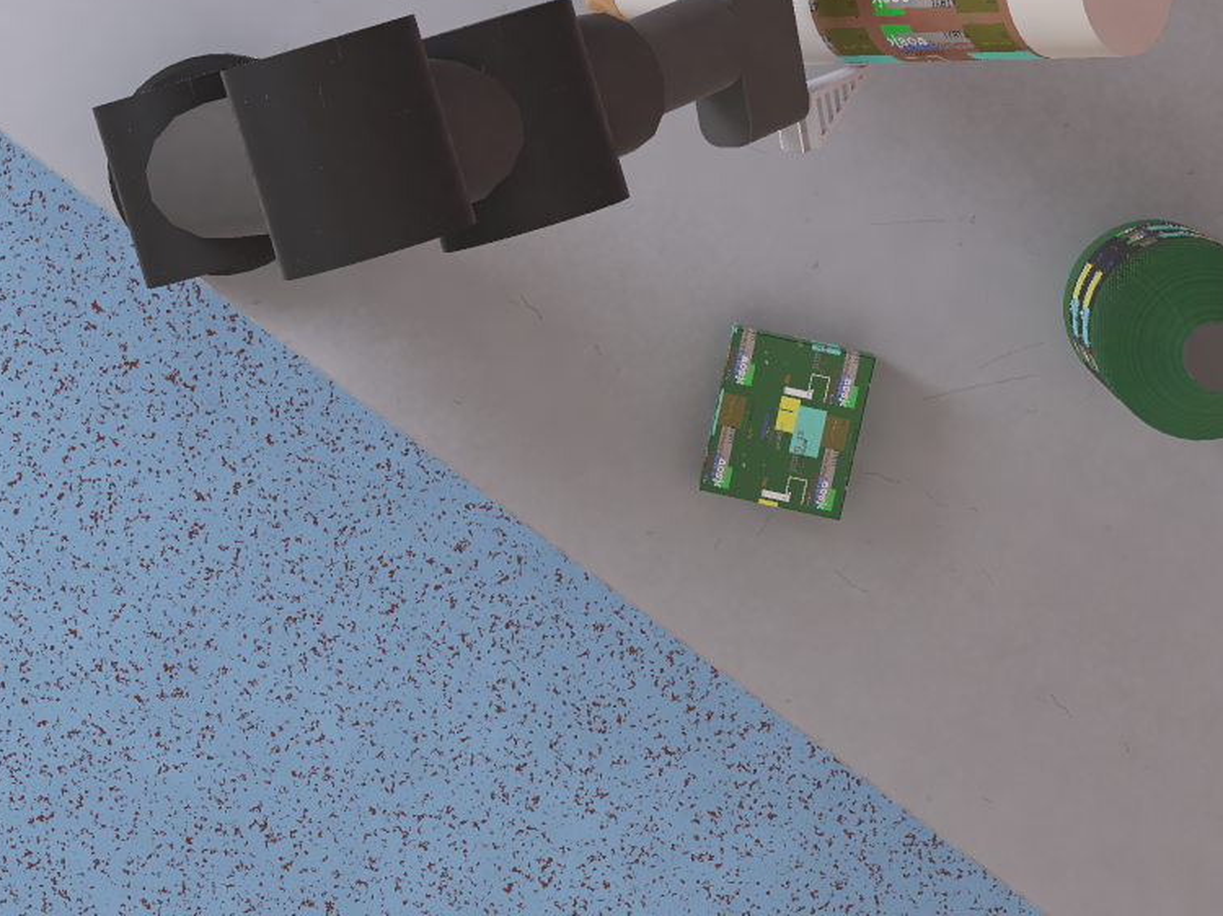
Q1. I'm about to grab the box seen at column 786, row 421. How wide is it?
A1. About 0.07 meters.

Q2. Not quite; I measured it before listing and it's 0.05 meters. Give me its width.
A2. 0.05 meters.

